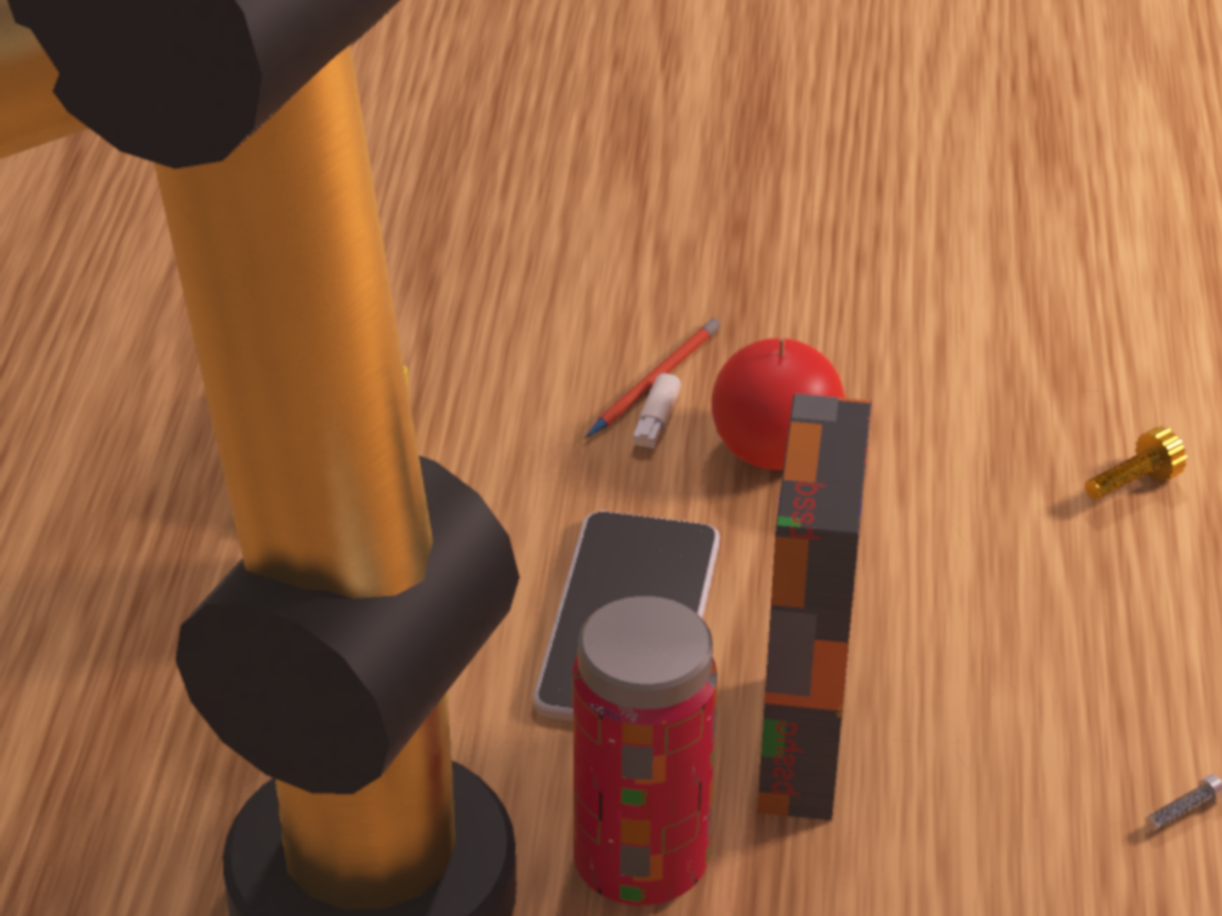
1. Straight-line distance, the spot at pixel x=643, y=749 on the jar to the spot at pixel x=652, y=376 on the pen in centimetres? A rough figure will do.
39 cm
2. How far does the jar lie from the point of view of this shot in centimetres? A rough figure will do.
110 cm
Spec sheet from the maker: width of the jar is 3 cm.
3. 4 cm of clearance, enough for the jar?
yes
